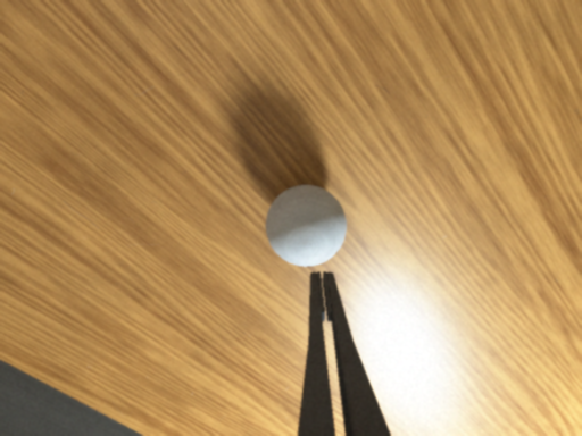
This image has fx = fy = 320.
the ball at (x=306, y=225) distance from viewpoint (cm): 19.8
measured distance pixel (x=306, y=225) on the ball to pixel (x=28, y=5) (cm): 21.2
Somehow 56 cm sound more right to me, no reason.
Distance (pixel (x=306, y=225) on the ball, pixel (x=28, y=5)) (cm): 21.2
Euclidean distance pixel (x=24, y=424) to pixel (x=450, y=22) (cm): 65.7
